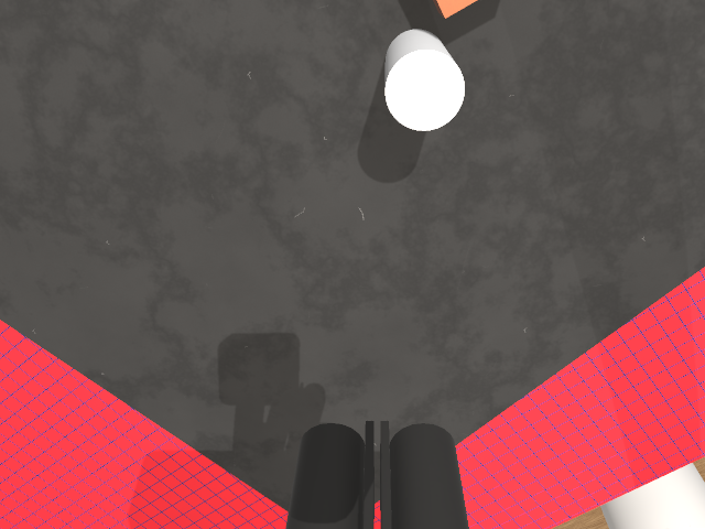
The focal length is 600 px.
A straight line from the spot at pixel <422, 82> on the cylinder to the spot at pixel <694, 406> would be 325 millimeters long.
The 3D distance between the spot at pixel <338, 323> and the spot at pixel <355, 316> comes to 12 millimeters.
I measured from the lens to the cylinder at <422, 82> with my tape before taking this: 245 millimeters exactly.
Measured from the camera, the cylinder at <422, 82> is 245 millimeters away.
